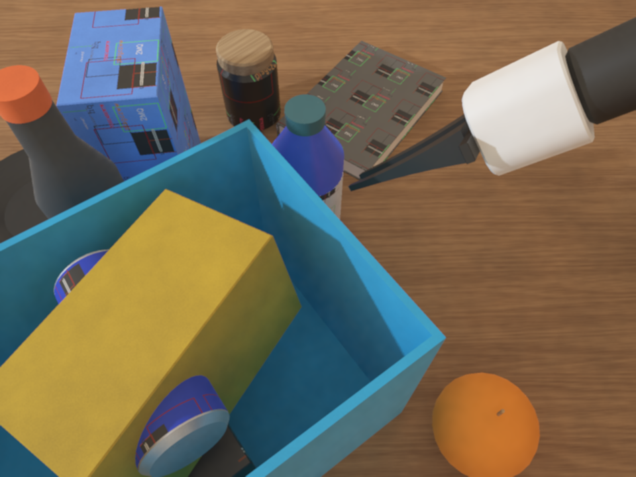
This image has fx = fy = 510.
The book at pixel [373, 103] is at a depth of 57.6 centimetres.
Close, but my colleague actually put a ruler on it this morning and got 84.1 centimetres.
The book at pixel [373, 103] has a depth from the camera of 84.1 centimetres.
